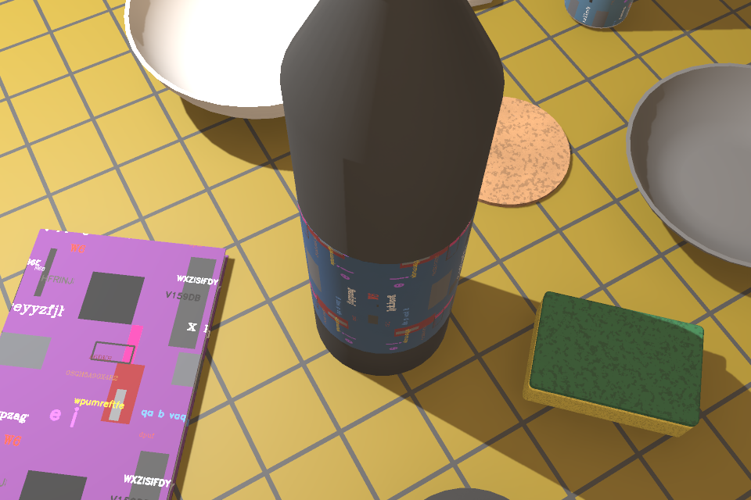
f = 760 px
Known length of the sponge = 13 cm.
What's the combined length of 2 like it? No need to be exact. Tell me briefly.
It works out to 26 cm.

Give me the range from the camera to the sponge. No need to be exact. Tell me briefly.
The camera depth at the sponge is 59 cm.

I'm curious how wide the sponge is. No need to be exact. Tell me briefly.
The sponge measures 9 cm across.

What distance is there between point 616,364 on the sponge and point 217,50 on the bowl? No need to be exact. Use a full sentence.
The Euclidean distance from point 616,364 on the sponge to point 217,50 on the bowl measures 49 cm.

